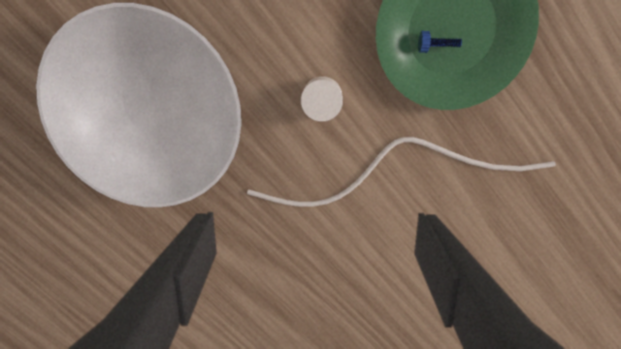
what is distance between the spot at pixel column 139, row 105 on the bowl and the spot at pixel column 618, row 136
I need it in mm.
479 mm
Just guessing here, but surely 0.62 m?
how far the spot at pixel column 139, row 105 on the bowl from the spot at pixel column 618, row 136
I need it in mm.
approx 479 mm
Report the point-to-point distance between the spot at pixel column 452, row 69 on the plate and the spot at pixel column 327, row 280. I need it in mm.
Approximately 267 mm.
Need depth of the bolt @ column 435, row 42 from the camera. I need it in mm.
374 mm, roughly.
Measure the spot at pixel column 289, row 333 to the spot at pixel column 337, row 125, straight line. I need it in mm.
Looks like 269 mm.
